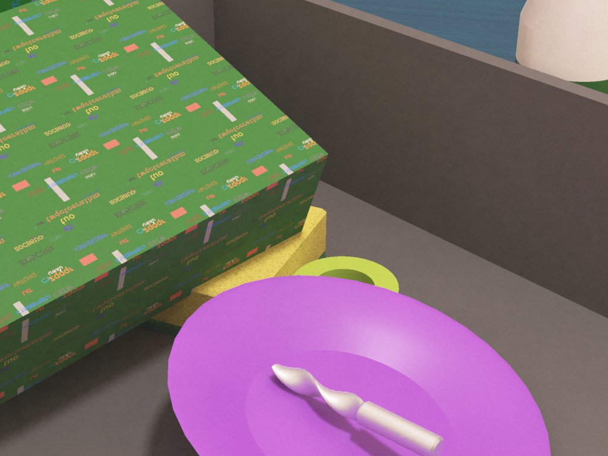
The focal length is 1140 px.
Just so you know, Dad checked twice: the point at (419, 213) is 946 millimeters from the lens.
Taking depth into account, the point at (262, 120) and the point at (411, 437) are 259 millimeters apart.
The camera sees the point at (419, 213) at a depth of 946 millimeters.
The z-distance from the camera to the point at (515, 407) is 729 millimeters.
